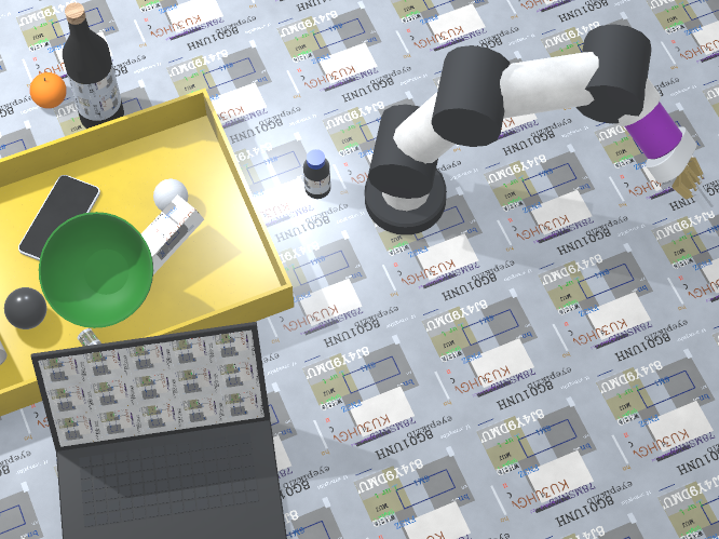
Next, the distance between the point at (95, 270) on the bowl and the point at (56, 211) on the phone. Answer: That's roughly 0.6 feet.
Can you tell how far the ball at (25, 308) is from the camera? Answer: Maybe 9 feet.
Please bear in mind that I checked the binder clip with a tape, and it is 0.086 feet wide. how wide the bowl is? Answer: 0.6 feet or so.
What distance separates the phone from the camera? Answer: Looks like 9.4 feet.
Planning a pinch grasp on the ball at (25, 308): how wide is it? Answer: About 0.2 feet across.
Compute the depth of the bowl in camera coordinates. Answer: Depth: 9.1 feet.
